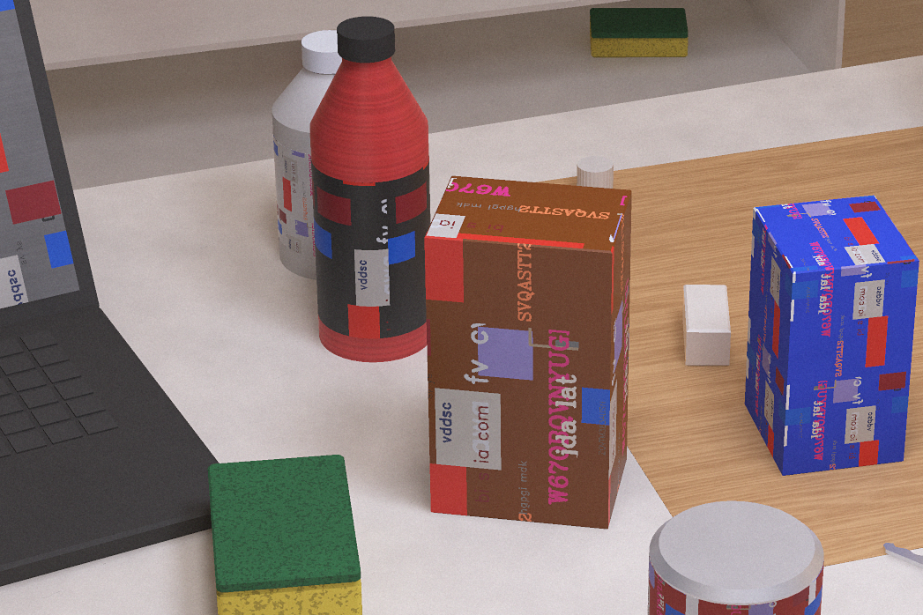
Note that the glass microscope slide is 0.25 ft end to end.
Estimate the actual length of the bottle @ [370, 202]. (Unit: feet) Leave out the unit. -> 0.6
